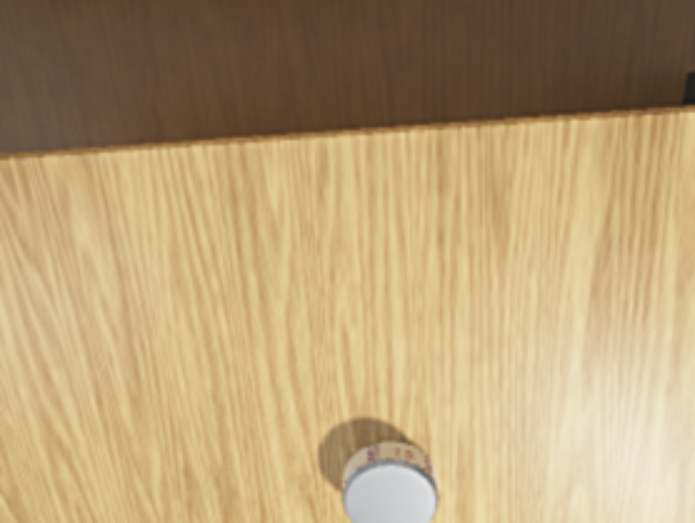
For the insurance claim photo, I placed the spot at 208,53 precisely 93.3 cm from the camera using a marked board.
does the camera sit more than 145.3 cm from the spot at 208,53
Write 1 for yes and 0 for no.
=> 0
